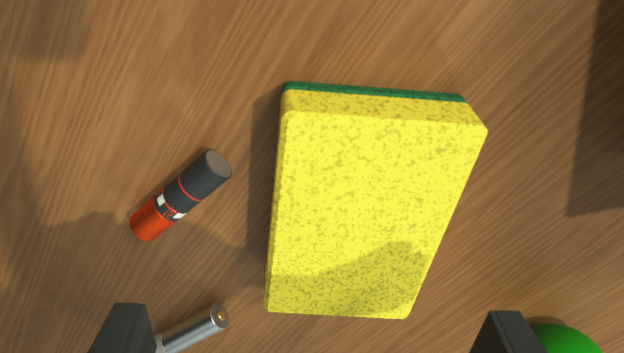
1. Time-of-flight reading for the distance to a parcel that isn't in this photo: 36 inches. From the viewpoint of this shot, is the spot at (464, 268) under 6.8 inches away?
No.
